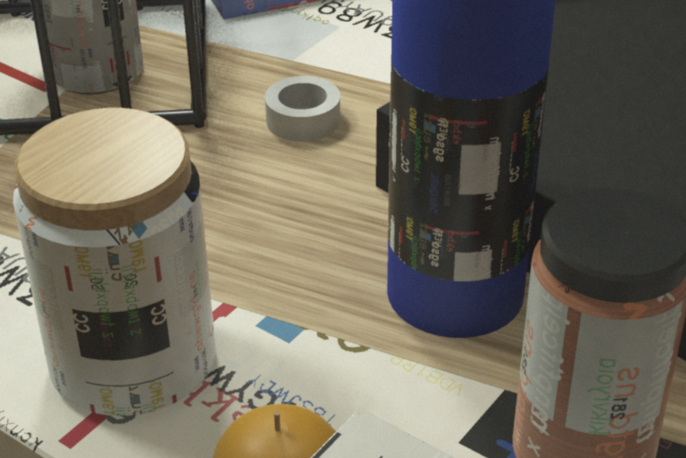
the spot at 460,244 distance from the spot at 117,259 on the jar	7 inches
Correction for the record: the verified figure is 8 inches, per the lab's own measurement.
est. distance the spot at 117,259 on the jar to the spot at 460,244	8 inches
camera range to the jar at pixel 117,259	26 inches
